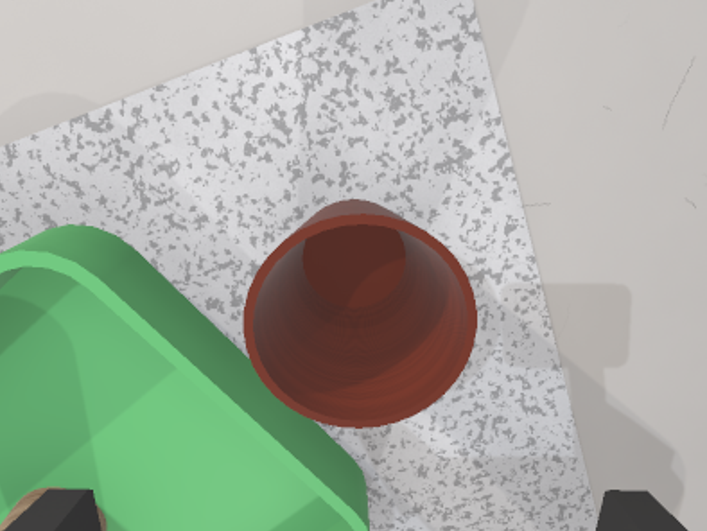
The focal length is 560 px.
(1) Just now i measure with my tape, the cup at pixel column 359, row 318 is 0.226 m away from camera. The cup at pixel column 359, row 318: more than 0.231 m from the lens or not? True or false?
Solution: False
